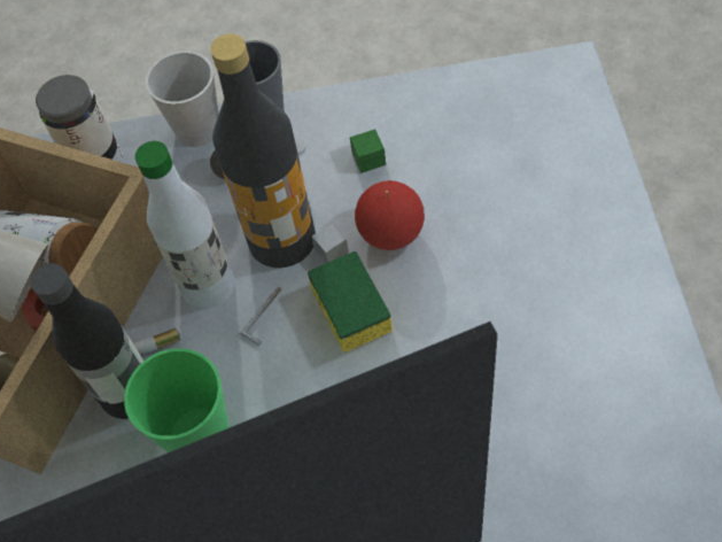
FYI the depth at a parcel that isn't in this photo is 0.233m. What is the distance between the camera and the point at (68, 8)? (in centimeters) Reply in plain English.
Seen from the camera, the point at (68, 8) lies at a depth of 265.4 cm.

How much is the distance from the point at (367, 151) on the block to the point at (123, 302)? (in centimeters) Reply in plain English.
Going straight from the point at (367, 151) on the block to the point at (123, 302) covers 31.5 cm.

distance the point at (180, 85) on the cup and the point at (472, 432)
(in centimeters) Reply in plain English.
Measured point to point, the point at (180, 85) on the cup and the point at (472, 432) are 70.8 cm apart.

